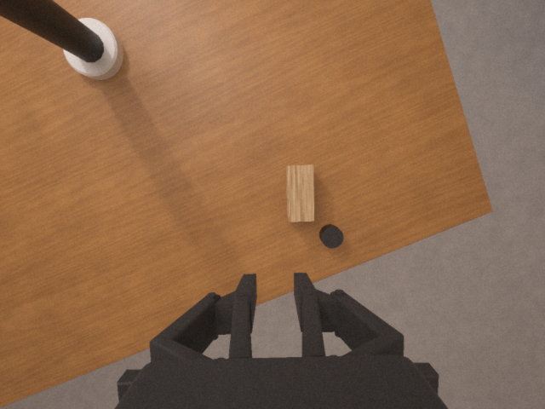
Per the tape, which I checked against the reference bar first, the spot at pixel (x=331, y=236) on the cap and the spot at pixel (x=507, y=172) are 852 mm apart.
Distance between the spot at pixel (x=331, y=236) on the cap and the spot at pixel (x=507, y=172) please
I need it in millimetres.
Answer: 852 mm
